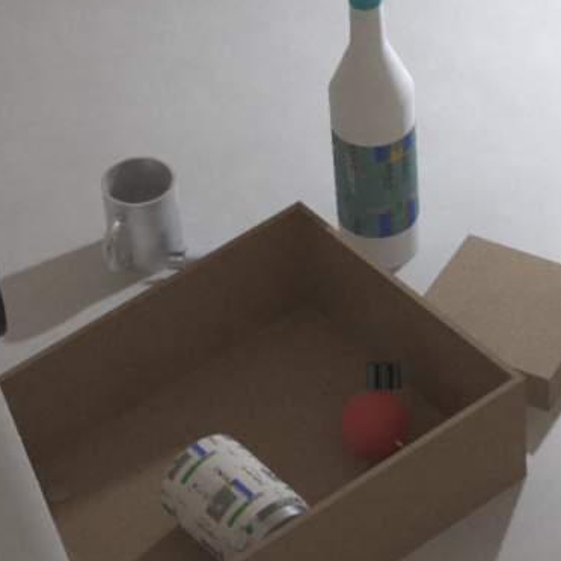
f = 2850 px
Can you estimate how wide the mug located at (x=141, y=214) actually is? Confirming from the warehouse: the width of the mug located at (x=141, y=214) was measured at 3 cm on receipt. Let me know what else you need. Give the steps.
Real size ~ 3.0 cm, as given
So the width is 3.0 cm.
